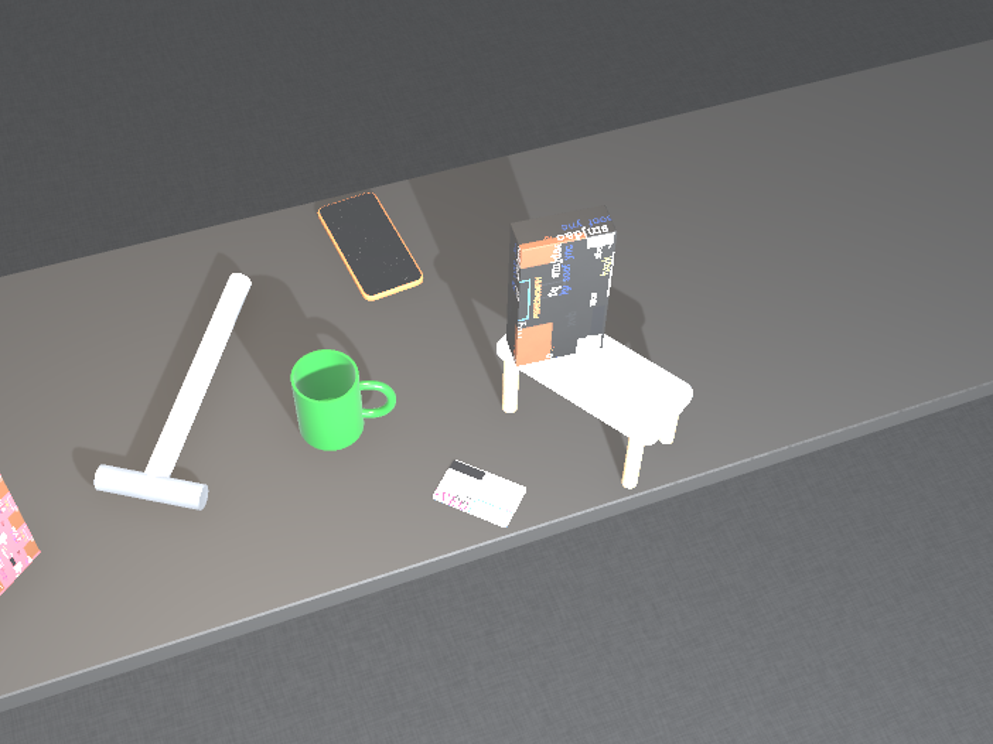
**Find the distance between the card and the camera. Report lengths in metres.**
1.48 m

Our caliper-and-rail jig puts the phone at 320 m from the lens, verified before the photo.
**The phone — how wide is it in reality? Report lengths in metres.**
0.07 m

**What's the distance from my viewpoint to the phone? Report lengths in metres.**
320 m can't be right. It looks like about 1.65 m.

